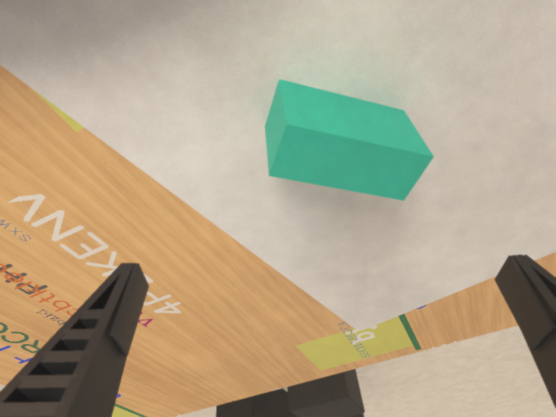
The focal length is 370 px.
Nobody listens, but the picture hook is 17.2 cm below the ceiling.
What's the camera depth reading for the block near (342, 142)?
Depth: 13.8 cm.

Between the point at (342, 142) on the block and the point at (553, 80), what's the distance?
Around 11 cm, point to point.

